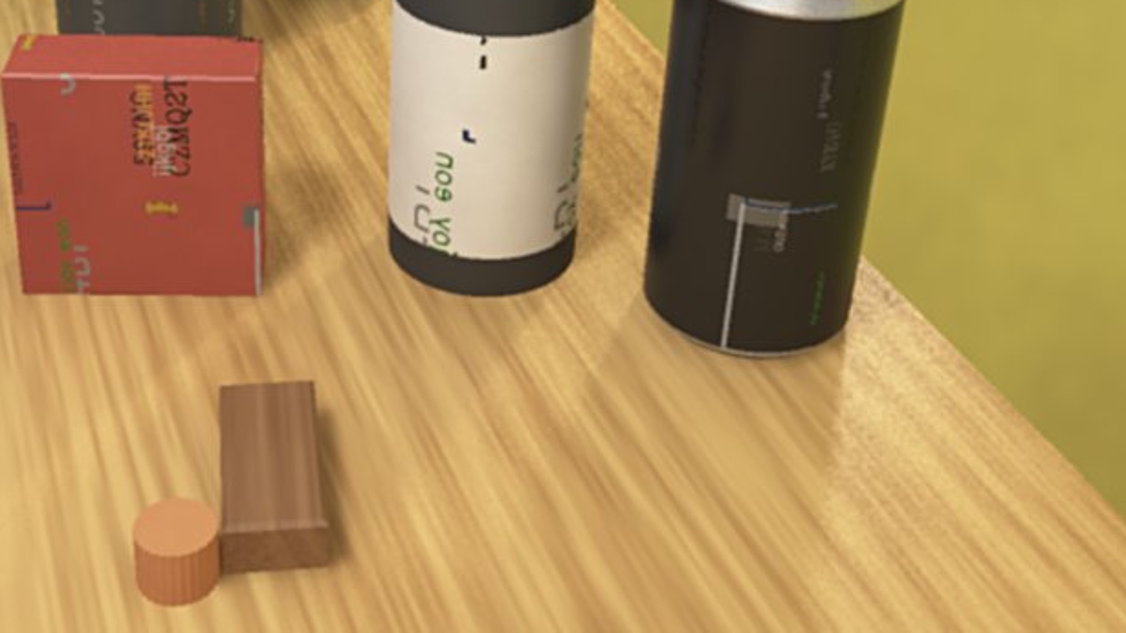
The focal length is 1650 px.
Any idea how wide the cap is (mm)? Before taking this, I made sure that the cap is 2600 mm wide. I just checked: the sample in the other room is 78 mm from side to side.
About 21 mm, going by the photo. Is 2600 mm a typo?
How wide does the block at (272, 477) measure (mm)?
around 26 mm
